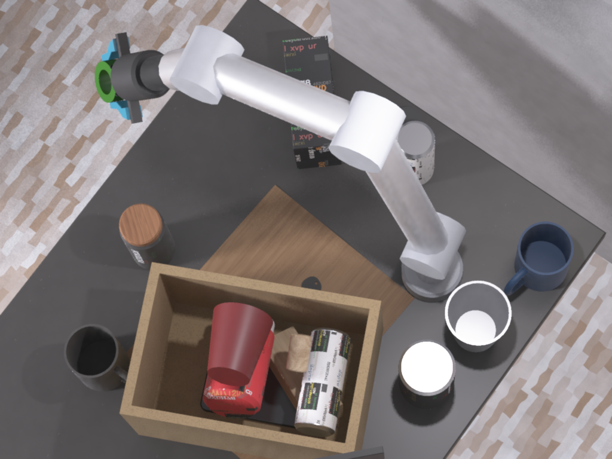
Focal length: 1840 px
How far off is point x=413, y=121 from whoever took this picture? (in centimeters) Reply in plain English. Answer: It's roughly 245 cm from the lens.
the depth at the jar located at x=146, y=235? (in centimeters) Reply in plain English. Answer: Its depth is about 242 cm.
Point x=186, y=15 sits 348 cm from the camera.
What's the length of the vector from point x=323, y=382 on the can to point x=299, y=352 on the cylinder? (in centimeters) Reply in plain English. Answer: 5 cm
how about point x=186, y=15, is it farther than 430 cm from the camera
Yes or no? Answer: No
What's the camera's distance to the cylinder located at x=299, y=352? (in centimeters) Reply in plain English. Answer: 237 cm from the camera.
